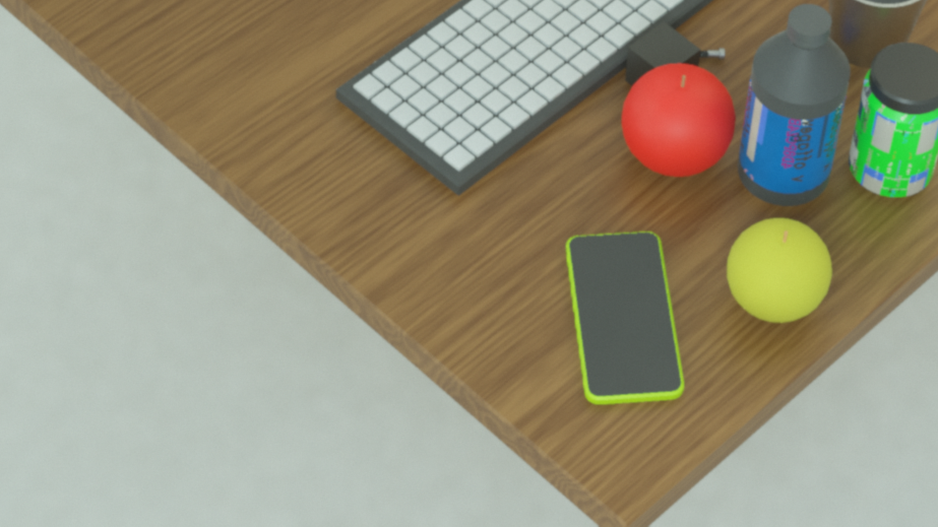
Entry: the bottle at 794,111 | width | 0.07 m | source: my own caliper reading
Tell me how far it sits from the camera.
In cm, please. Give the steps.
Actual size ~ 7.0 cm (from the question)
Edges: (748, 96), (841, 112)
Apparent size = sqrt((841 - 748)**2 + (112 - 96)**2) = 94 px
Focal length ~ 2510 px
Distance = focal length * actual size / apparent size = 2510 * 7.0 / 94 = 186.9 cm
